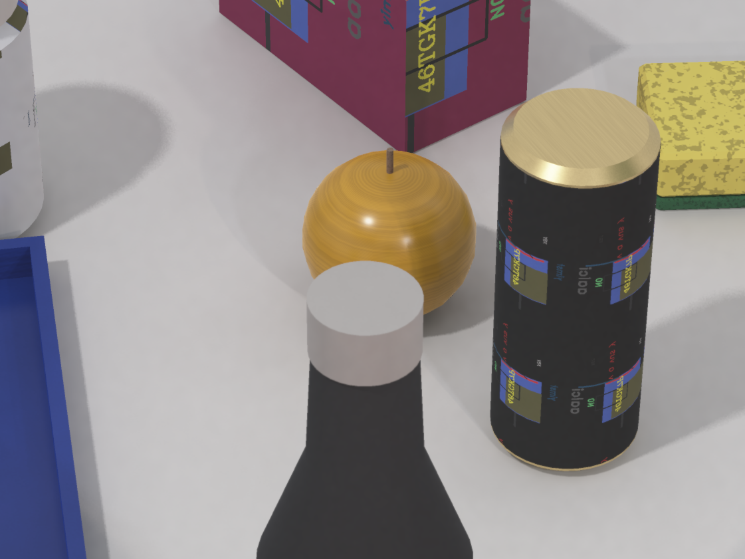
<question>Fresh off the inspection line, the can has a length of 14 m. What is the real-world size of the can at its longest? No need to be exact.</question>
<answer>That 14 m doesn't fit this picture. I'd estimate 14 centimetres.</answer>
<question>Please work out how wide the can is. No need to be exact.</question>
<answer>5 centimetres</answer>
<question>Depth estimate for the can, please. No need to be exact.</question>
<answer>99 centimetres</answer>
